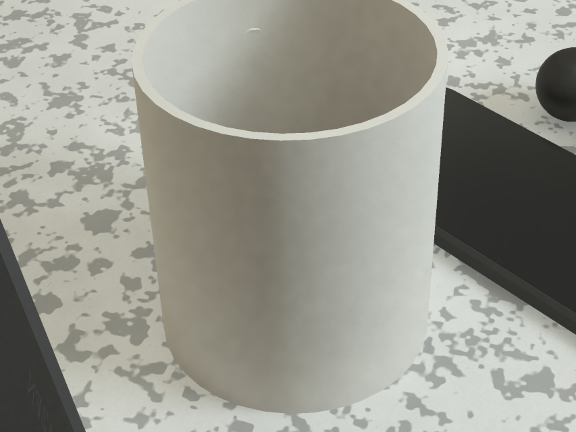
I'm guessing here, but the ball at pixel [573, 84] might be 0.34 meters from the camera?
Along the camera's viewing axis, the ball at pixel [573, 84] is 0.45 meters out.
